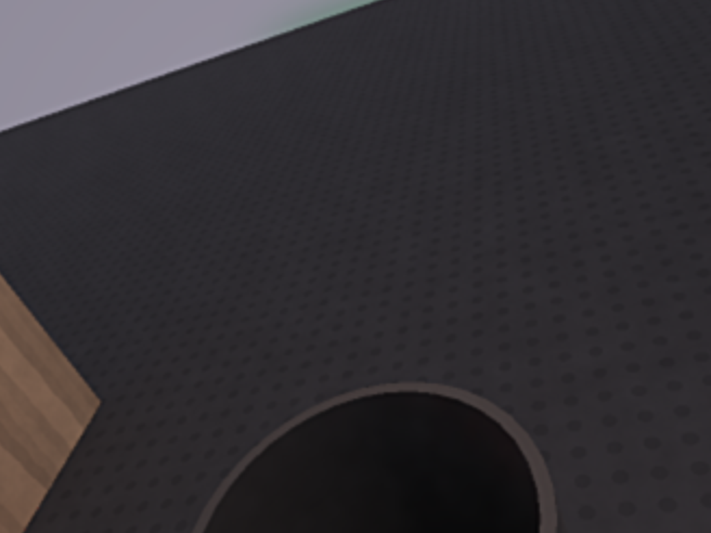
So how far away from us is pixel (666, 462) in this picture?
1017 millimeters.
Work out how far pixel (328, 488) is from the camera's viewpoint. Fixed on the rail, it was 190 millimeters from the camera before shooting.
190 millimeters.
